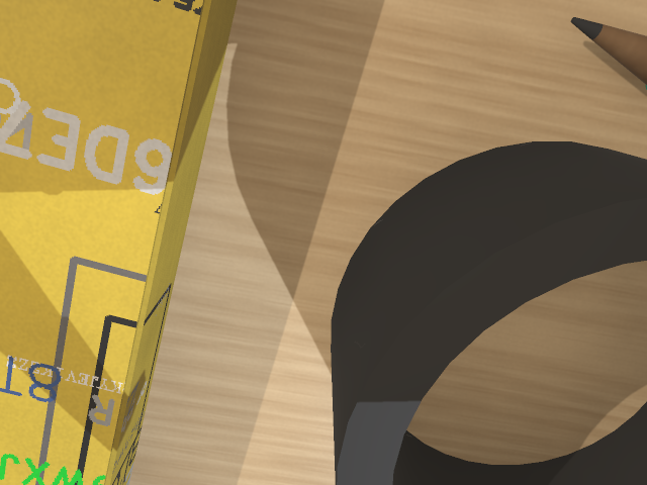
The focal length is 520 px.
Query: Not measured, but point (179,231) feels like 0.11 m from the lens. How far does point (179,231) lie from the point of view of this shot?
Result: 0.109 m
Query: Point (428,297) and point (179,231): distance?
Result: 0.059 m
